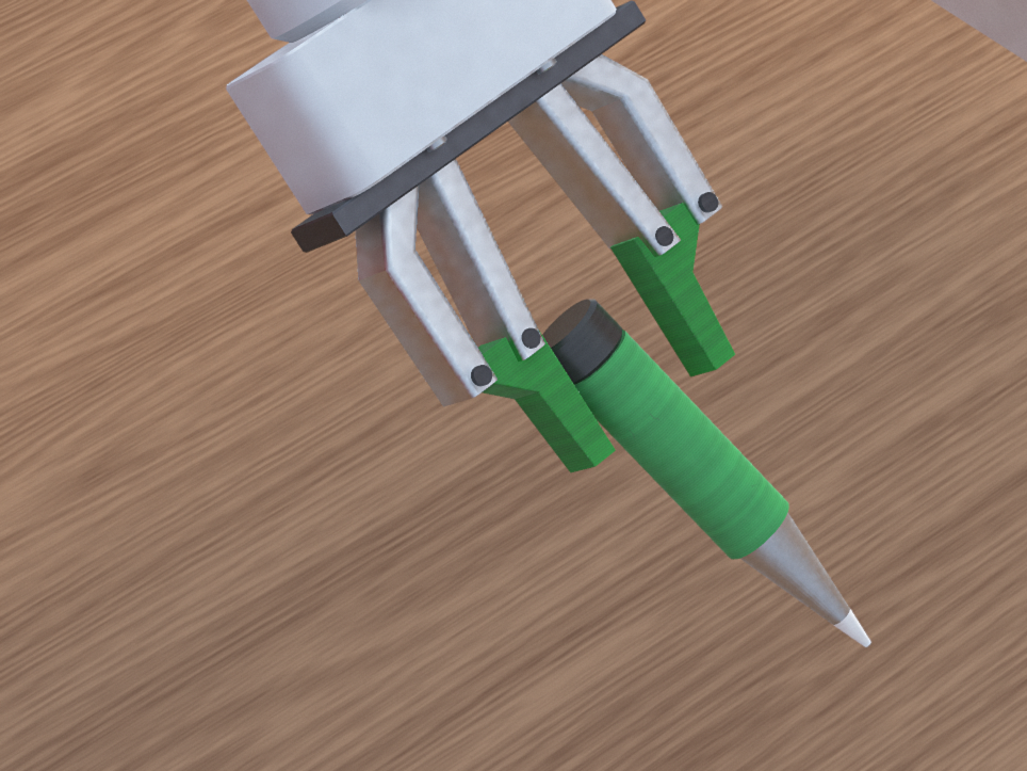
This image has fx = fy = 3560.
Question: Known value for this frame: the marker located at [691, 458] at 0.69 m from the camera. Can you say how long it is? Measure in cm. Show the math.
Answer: Distance from the camera ≈ 69.0 cm (your figure)
Endpoints: (557, 319), (867, 645)
Span in pixels = √((867 − 557)² + (645 − 319)²) = 450 px
Real span = distance from the camera × span in pixels / focal length = 69.0 × 450 / 3560 = 8.7 cm
